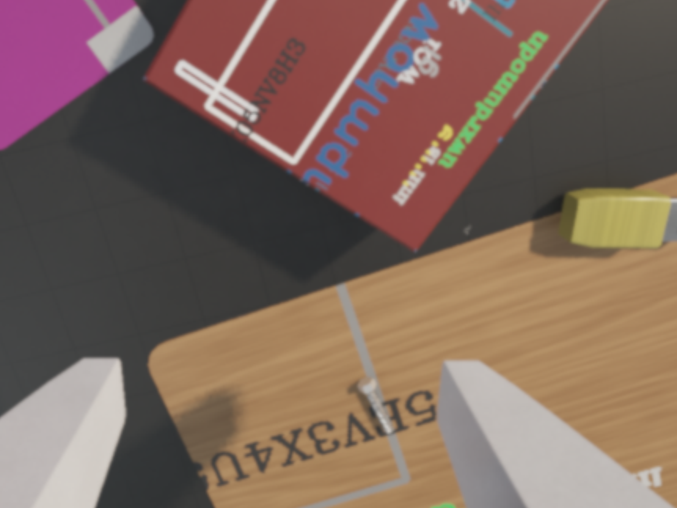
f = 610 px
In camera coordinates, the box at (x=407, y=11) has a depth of 12.9 cm.
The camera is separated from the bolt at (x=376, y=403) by 19.2 cm.
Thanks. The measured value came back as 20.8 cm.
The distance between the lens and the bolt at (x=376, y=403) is 20.8 cm.
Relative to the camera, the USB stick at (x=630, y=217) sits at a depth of 18.8 cm.
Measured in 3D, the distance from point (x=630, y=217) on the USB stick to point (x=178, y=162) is 13.3 cm.
